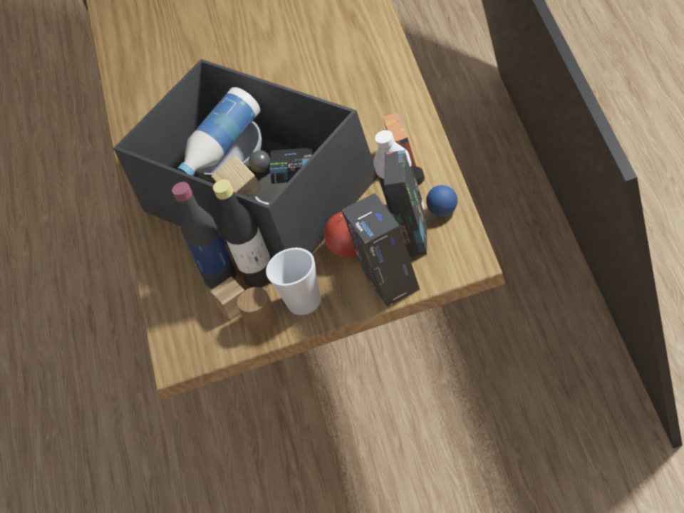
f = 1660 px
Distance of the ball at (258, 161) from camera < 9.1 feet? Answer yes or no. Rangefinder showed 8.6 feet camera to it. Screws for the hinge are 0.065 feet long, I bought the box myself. yes
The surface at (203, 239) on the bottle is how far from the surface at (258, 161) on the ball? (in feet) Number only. 0.6
